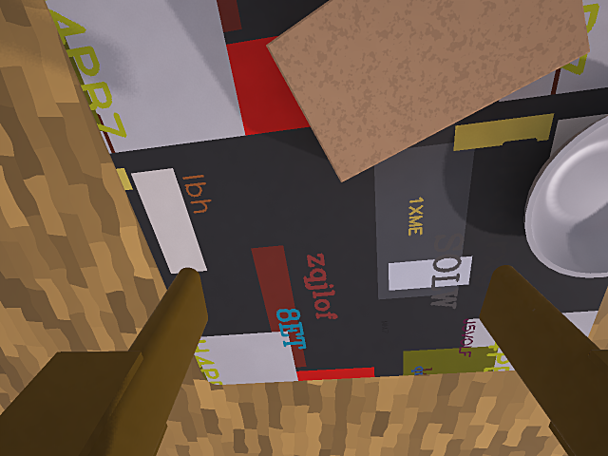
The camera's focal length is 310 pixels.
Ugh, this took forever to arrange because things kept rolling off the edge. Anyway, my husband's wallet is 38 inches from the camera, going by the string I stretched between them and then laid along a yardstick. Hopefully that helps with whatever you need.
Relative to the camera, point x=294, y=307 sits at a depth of 9 inches.
